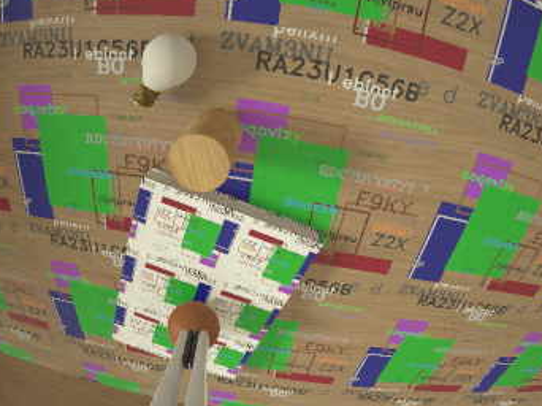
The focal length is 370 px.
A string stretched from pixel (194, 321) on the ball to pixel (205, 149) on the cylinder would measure 13.8 cm.
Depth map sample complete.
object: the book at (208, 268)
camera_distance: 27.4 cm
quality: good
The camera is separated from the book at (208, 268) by 27.4 cm.
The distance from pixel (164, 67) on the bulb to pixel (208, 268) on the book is 15.2 cm.
